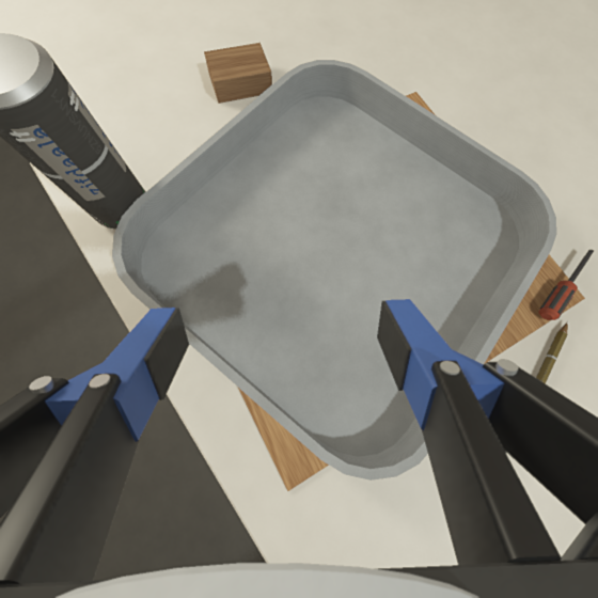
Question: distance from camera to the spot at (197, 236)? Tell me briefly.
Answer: I'd say 27.8 cm.

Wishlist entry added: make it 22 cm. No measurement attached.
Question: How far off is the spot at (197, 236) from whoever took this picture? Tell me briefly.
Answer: The camera is 27.8 cm from the spot at (197, 236).

